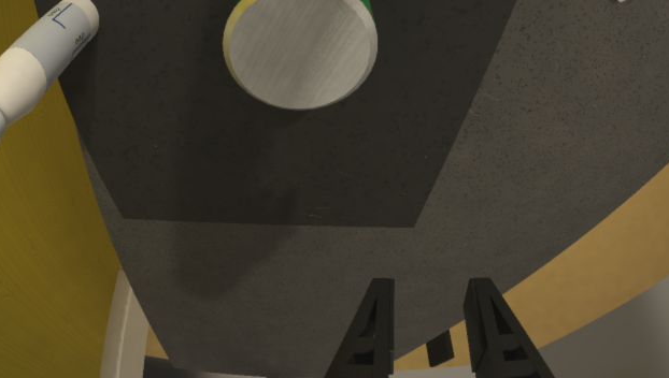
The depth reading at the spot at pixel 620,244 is 80 inches.
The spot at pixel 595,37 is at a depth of 10 inches.
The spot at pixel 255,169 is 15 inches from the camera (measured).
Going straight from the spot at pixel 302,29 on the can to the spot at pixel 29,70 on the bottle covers 7 inches.
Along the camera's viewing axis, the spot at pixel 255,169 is 15 inches out.
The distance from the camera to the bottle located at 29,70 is 6 inches.
